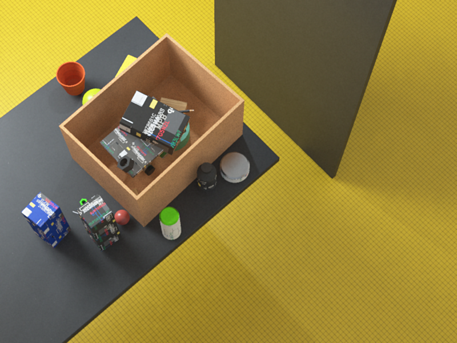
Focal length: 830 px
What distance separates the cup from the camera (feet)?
8.2 feet

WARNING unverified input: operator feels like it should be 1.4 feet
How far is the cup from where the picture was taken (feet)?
8.2 feet

